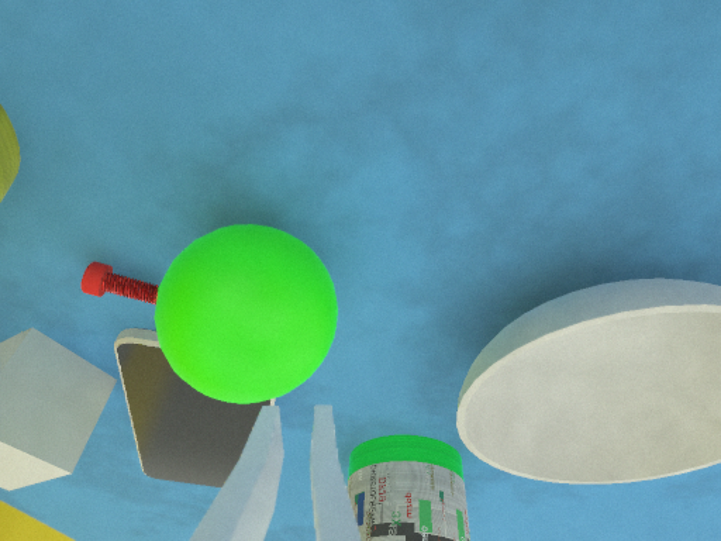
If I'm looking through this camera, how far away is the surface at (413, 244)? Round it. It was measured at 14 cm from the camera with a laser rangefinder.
14 cm.

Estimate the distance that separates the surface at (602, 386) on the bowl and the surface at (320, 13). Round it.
16 cm.

